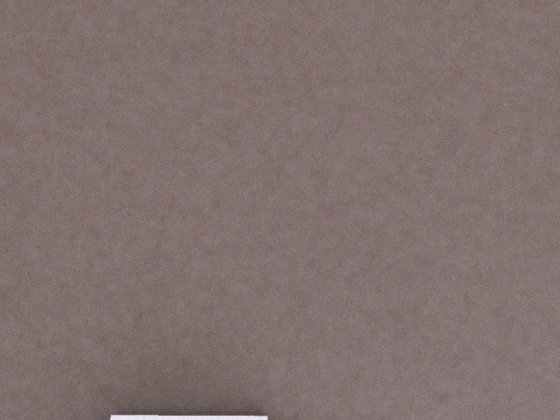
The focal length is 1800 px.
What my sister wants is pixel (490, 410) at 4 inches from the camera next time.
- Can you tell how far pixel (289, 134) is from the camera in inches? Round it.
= 22
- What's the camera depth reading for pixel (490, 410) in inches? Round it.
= 25
